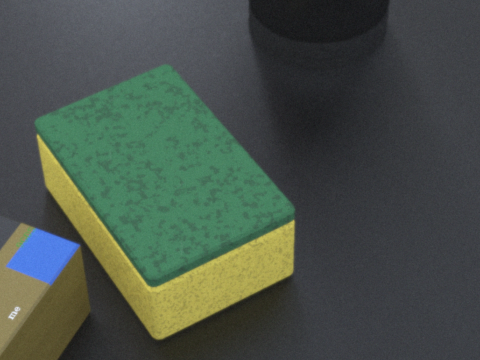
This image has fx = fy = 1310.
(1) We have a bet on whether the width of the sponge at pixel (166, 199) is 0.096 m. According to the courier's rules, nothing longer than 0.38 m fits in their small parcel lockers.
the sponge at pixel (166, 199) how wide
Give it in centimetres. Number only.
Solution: 6.7
